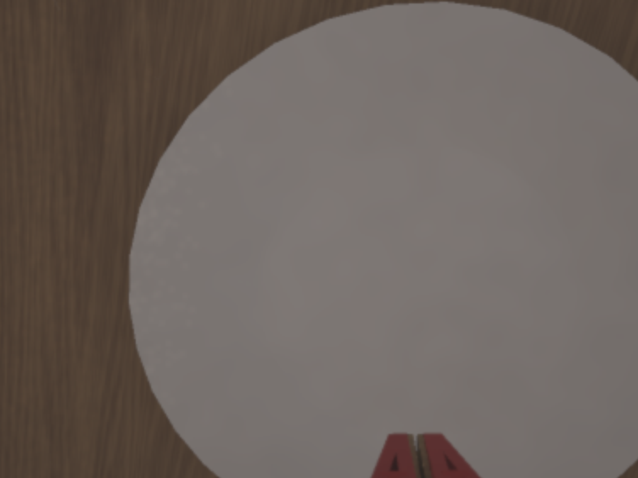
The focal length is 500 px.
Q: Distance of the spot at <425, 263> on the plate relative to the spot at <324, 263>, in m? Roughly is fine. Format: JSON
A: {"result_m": 0.04}
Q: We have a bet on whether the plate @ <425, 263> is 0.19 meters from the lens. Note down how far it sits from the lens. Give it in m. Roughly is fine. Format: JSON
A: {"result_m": 0.2}
